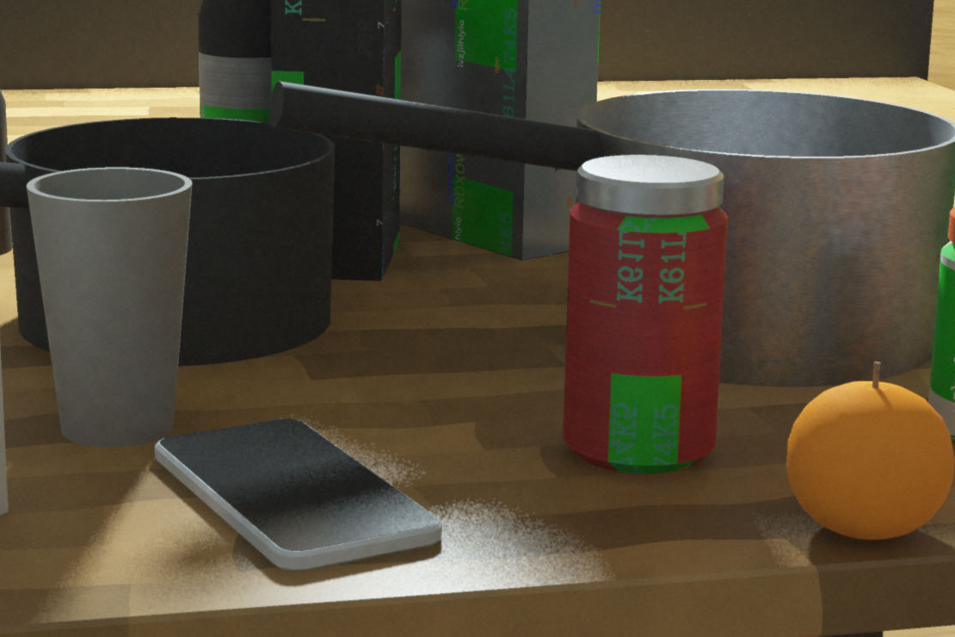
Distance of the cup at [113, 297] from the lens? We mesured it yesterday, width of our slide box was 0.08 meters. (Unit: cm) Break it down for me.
Actual size ≈ 5.8 cm
Opposite edges: (44, 307), (181, 307)
Size in the image = 181 − 44 = 137 px
Focal length ≈ 1940 px
Depth = focal length × actual size ÷ size in the image = 1940 × 5.8 ÷ 137 = 82.1 cm
